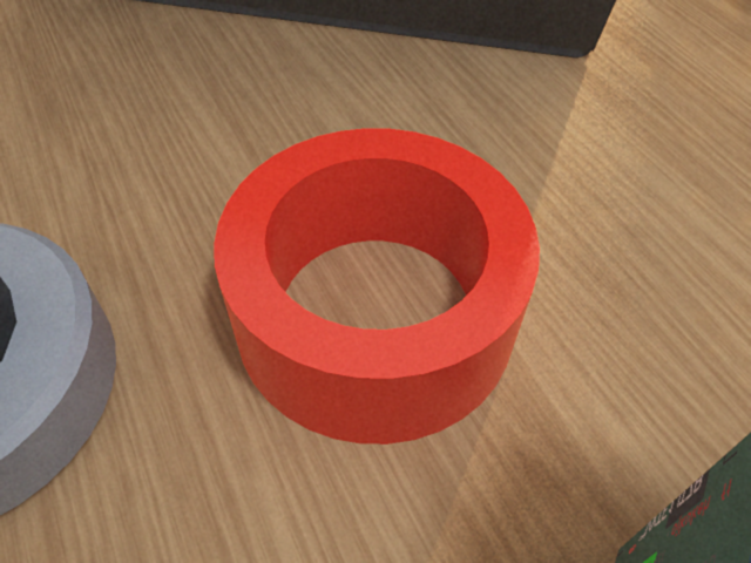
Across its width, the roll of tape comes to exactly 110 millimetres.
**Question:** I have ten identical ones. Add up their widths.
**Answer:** It works out to 1100 millimetres.

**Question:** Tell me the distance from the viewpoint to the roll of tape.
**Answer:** Depth: 278 millimetres.

